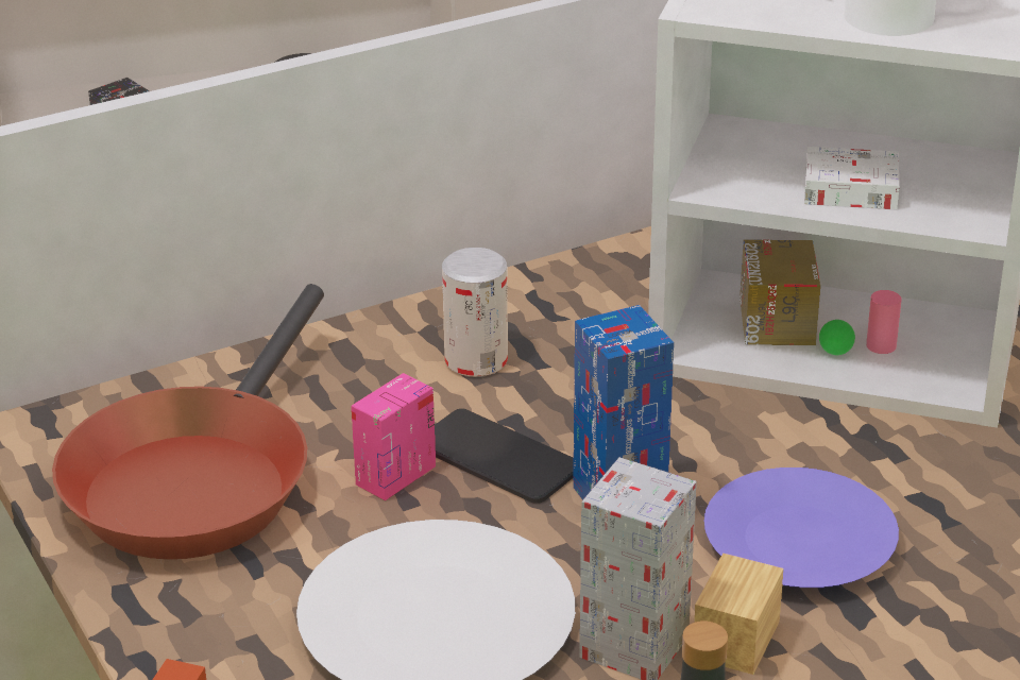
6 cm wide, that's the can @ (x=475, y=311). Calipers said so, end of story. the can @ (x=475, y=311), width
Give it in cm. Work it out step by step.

True size ≈ 6.0 cm (given)
There's nothing to calculate: the width is 6.0 cm.
